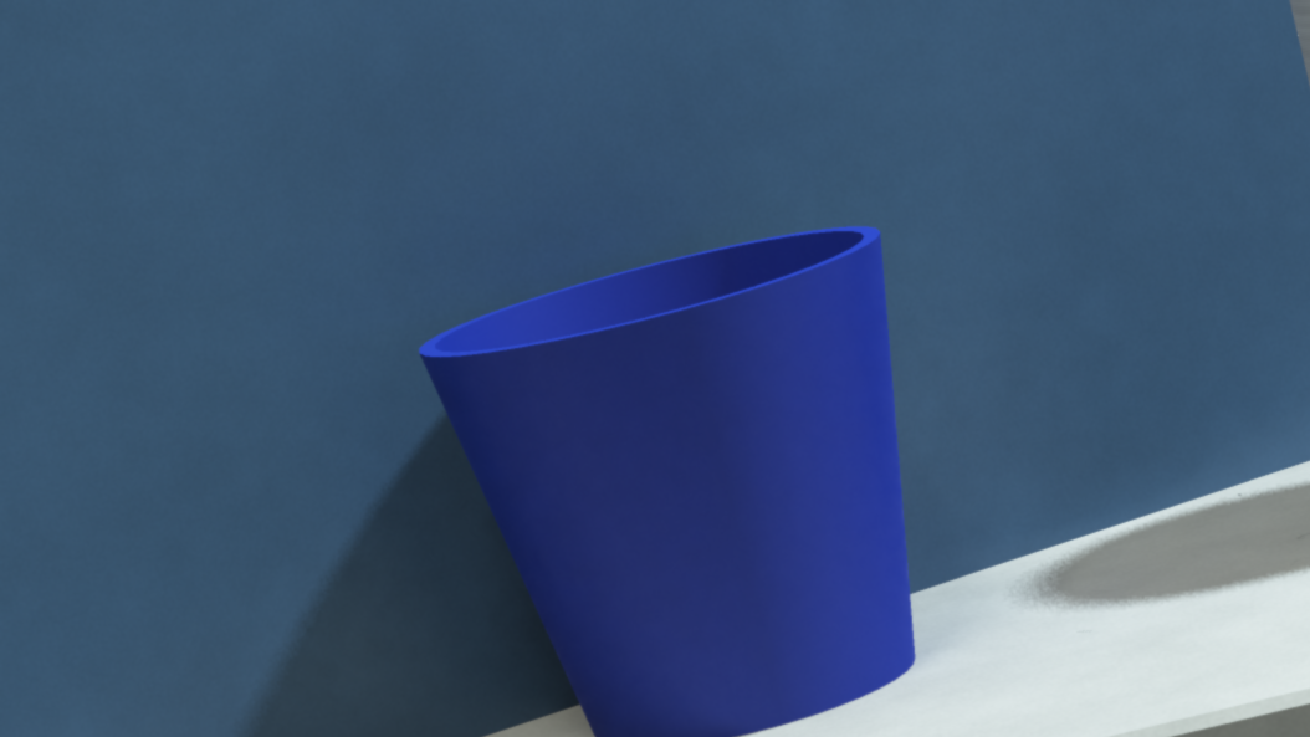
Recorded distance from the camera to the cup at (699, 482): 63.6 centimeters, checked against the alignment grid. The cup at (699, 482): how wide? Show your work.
Distance from the camera ≈ 63.6 cm (as stated)
Edges: (508, 547), (898, 449)
Size in pixels = sqrt((898 - 508)^2 + (547 - 449)^2) = 402 px
Focal length ≈ 4770 px
True size = distance from the camera * size in pixels / focal length = 63.6 * 402 / 4770 = 5.4 cm
